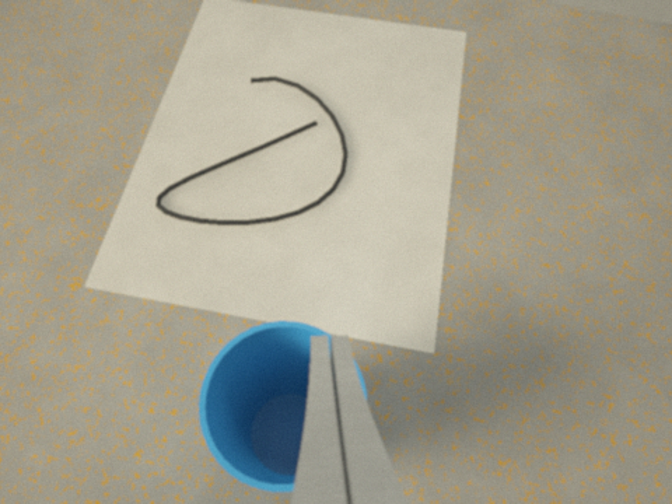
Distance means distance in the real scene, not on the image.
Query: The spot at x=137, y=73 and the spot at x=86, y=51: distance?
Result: Approximately 2.3 inches
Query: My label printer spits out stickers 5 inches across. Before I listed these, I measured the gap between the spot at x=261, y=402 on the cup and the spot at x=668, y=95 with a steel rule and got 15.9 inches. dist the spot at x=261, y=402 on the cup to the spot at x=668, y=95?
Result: 15.9 inches
